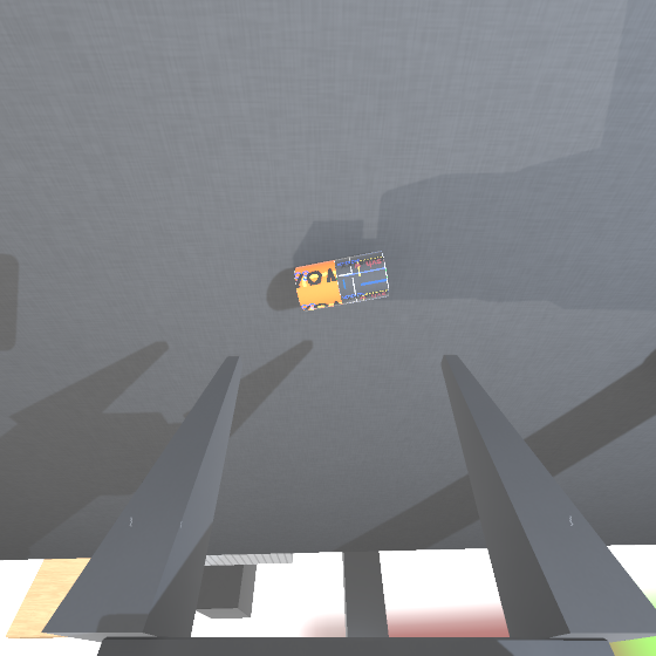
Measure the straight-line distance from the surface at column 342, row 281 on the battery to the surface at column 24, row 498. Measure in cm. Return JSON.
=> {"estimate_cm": 54.7}
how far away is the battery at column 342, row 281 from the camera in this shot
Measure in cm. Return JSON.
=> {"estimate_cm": 17.8}
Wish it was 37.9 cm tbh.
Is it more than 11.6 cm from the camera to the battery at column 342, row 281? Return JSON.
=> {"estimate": true}
